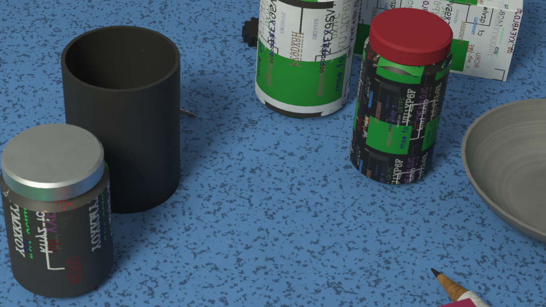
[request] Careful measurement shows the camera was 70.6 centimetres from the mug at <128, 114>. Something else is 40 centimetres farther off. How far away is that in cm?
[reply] 110.6 centimetres.
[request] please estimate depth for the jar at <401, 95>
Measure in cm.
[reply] Approximately 74.7 centimetres.
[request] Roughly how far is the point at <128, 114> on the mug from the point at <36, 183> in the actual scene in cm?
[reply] Approximately 10.1 centimetres.
